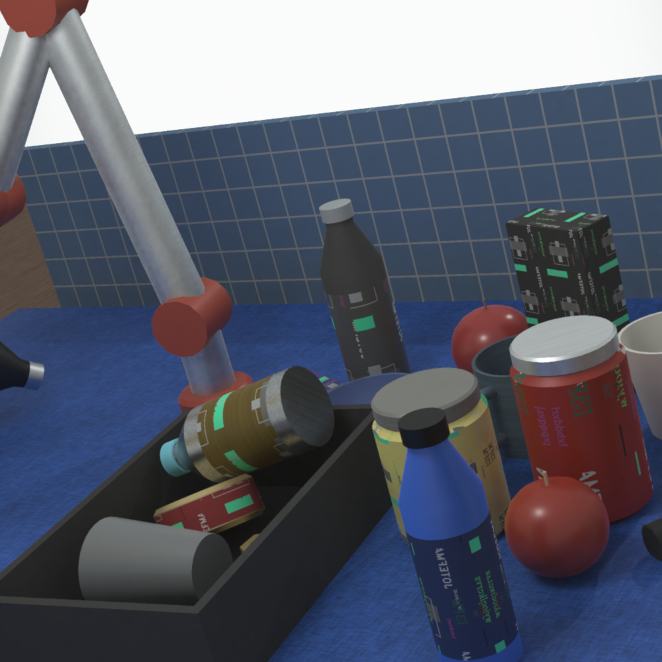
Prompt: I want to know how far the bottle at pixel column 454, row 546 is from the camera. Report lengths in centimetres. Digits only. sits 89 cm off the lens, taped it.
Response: 89

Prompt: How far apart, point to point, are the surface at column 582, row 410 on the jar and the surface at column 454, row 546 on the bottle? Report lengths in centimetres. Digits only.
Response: 18

